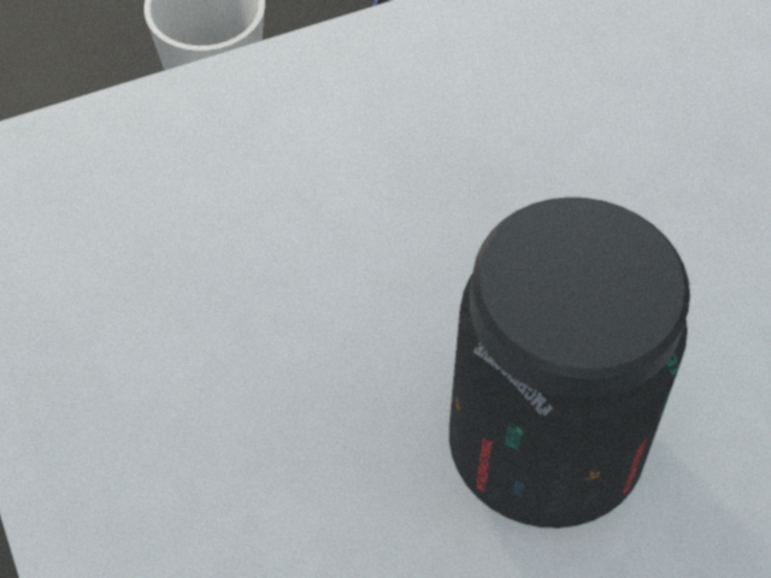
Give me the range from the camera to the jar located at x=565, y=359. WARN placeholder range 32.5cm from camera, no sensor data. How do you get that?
Physical span ≈ 6.1 cm
Opposite edges: (457, 326), (668, 397)
Apparent span = √((668 - 457)² + (397 - 326)²) = 223 px
Focal length ≈ 1430 px
Depth = focal length × physical span / apparent span = 1430 × 6.1 / 223 = 39.1 cm
